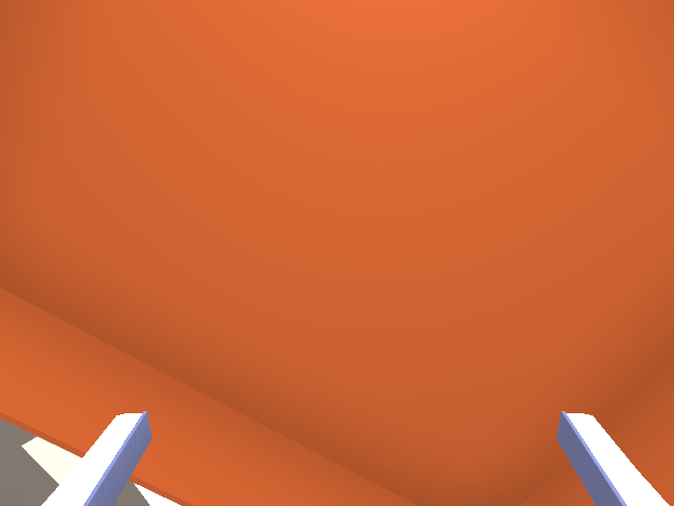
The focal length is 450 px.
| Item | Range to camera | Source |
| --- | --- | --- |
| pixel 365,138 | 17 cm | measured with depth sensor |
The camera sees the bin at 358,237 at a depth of 18.2 cm.
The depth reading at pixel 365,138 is 17 cm.
